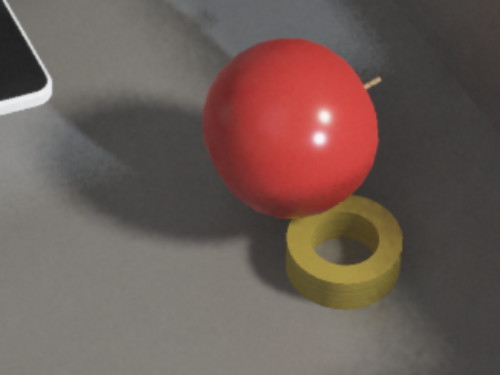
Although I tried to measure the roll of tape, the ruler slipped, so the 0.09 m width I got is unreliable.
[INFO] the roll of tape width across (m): 0.05
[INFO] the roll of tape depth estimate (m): 1.37
